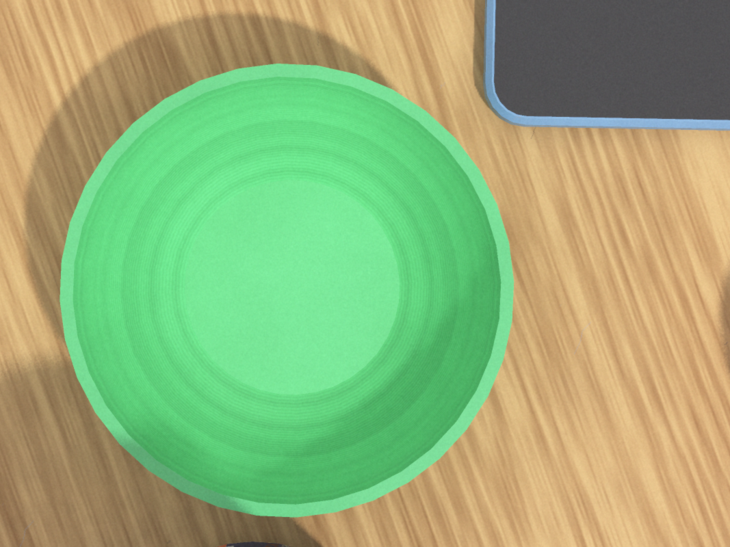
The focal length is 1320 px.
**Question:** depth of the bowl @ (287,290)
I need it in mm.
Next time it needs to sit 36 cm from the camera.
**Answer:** 336 millimeters.

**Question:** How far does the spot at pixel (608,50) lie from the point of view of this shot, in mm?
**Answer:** 332 millimeters.

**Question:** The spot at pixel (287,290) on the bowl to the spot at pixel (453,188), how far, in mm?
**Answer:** 52 millimeters.

